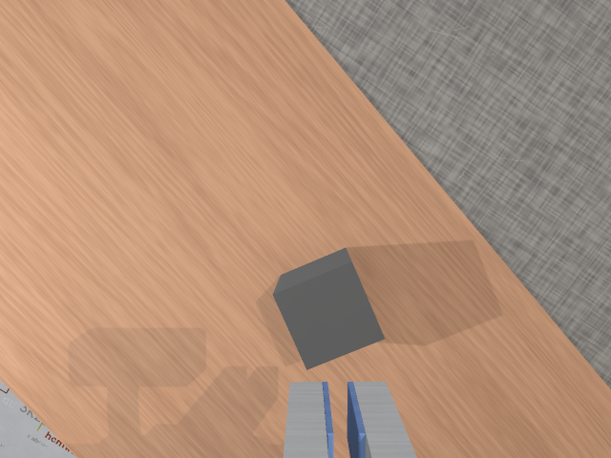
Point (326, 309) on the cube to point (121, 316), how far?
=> approximately 15.4 centimeters
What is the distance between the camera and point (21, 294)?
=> approximately 28 centimeters
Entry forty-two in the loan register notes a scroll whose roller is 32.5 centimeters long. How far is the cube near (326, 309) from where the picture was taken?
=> approximately 22.3 centimeters
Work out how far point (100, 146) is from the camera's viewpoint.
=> approximately 26.6 centimeters
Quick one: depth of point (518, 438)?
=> approximately 28 centimeters
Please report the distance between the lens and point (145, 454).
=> approximately 29.1 centimeters
